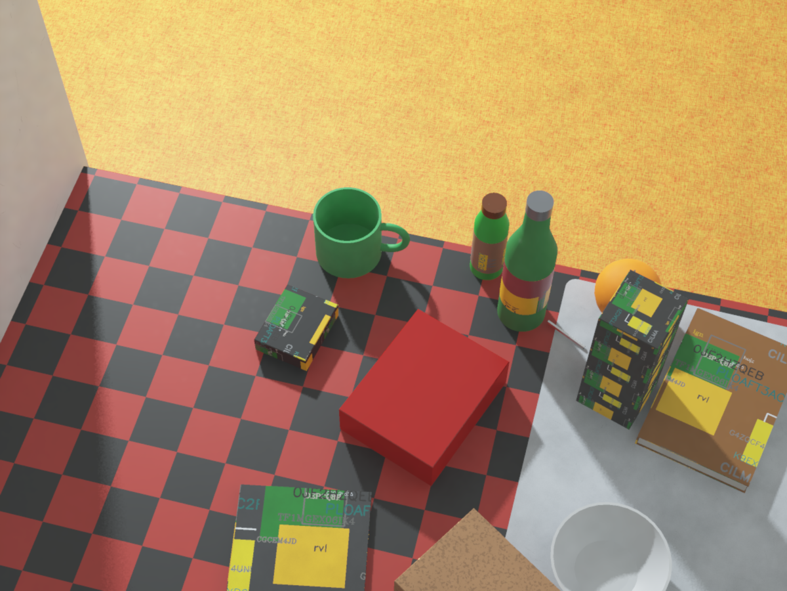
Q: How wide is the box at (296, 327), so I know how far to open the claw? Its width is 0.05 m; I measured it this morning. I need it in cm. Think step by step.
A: True span ≈ 5.0 cm (given)
No estimate is needed, so the answer is 5.0 cm.
